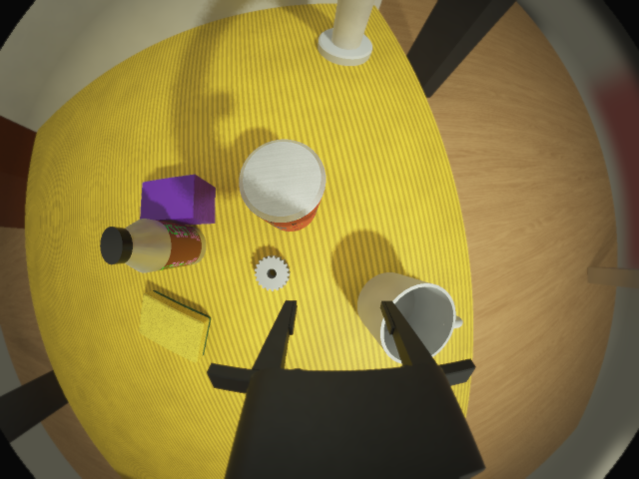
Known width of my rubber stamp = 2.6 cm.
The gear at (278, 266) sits 26 cm from the camera.
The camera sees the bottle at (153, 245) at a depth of 16 cm.
